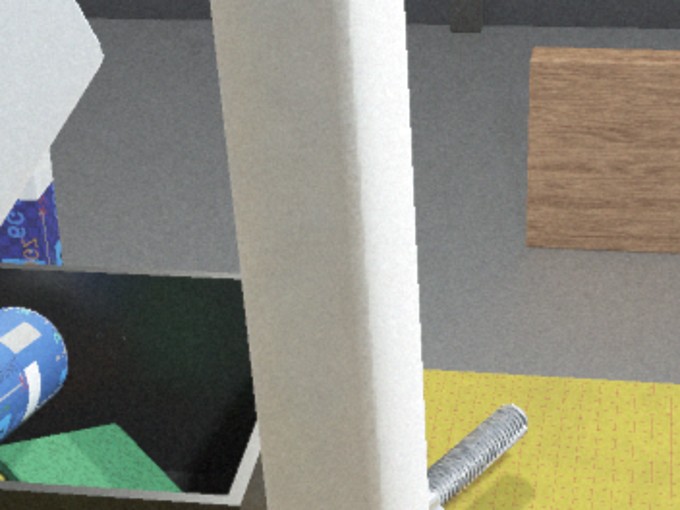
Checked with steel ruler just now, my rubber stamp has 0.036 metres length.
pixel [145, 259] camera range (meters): 3.172
